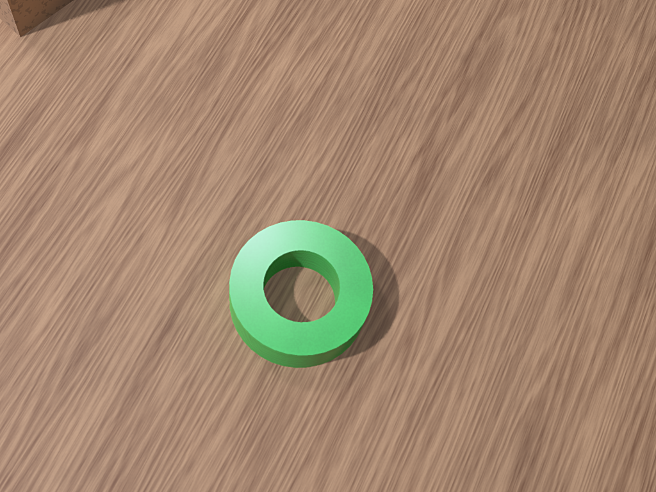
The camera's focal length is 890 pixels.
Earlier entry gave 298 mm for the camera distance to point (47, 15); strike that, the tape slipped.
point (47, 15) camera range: 427 mm
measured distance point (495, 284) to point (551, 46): 137 mm
